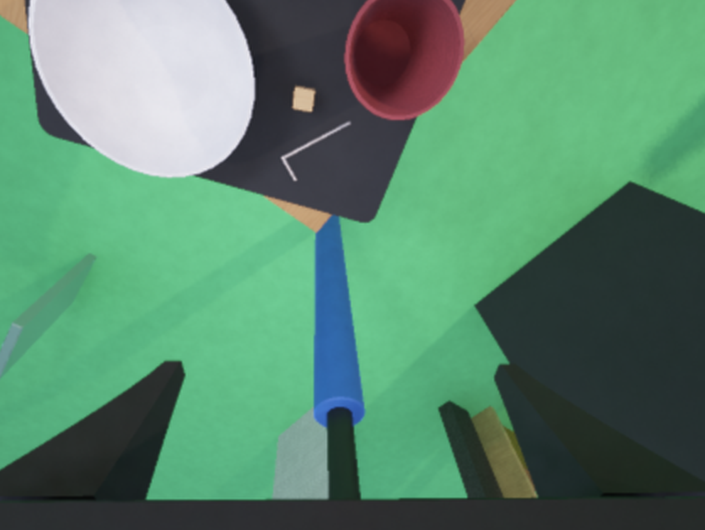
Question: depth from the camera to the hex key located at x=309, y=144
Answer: roughly 14.5 inches

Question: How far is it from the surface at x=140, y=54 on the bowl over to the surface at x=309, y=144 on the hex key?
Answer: roughly 6.9 inches

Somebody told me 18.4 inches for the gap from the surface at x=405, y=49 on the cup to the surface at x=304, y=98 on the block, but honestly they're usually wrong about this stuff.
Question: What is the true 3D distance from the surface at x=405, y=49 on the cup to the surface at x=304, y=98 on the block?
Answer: roughly 4.2 inches

